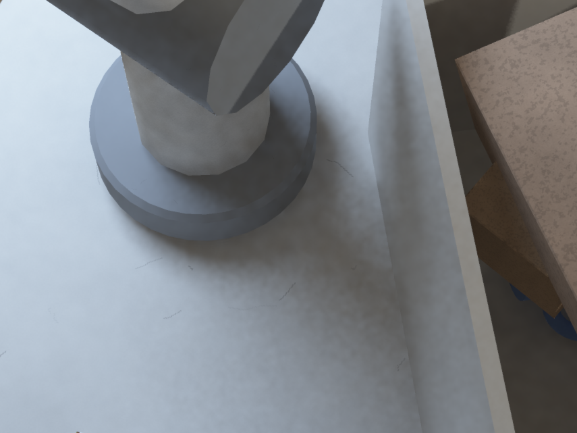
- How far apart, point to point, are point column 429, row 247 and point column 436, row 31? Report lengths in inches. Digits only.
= 5.5
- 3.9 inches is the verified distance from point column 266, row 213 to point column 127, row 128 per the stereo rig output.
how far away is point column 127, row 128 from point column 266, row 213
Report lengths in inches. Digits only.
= 3.9
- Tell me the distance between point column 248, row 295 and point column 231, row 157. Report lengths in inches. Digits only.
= 3.4
